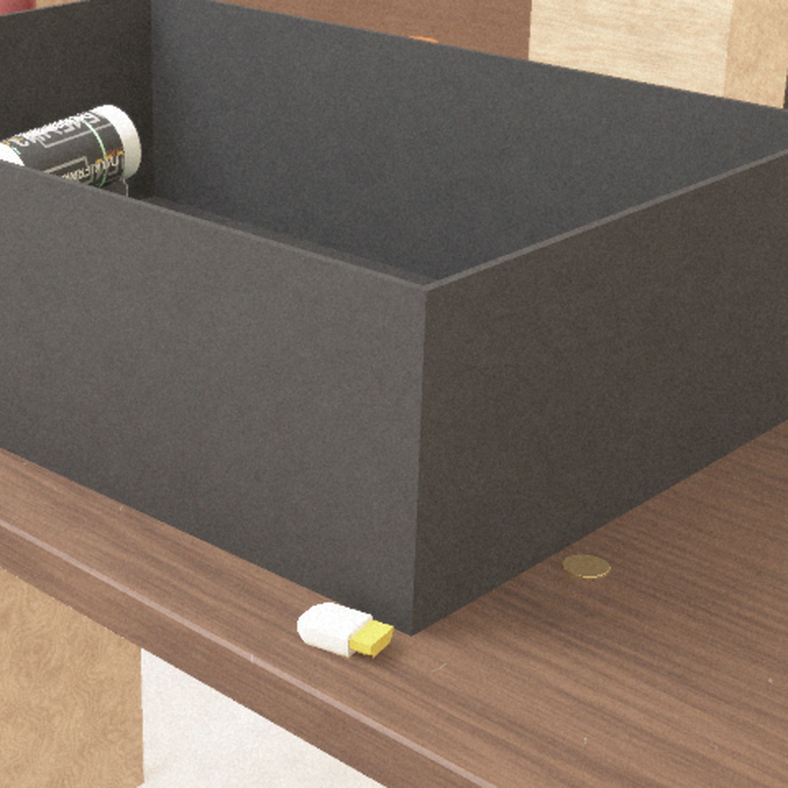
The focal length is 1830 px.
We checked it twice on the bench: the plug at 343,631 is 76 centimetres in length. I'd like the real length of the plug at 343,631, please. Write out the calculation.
76 centimetres can't be right, so I'll go by the picture.
Depth ≈ 83.3 cm
Edge pixels: (299, 617), (385, 644)
Apparent size = √((385 - 299)² + (644 - 617)²) = 90 px
Actual size = depth · apparent size / focal length = 83.3 · 90 / 1830 = 4.1 cm
